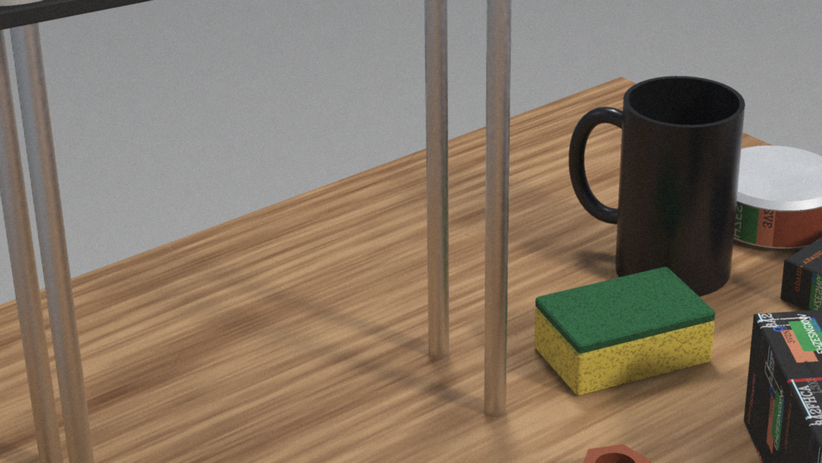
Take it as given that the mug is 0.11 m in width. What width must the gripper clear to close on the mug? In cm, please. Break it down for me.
True size = 11.0 cm (from the question)
No estimate is needed, so the answer is 11.0 cm.
